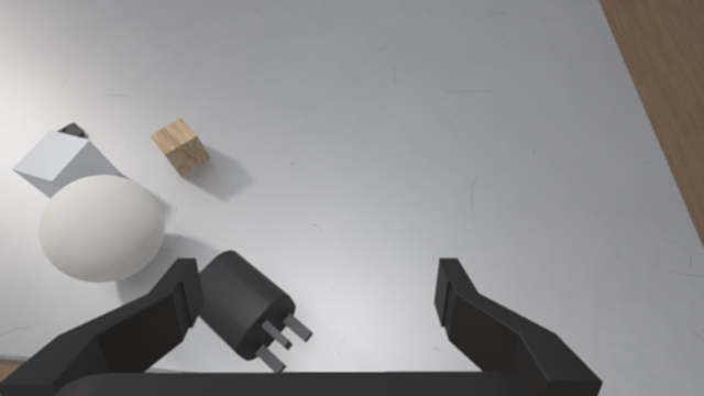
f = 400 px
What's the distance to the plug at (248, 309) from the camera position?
20.9 cm.
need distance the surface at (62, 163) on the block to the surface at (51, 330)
11.2 cm.
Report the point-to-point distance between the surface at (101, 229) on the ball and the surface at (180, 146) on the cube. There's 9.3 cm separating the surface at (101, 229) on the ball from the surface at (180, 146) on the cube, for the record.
9.3 cm.
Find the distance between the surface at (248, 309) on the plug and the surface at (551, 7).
38.9 cm.
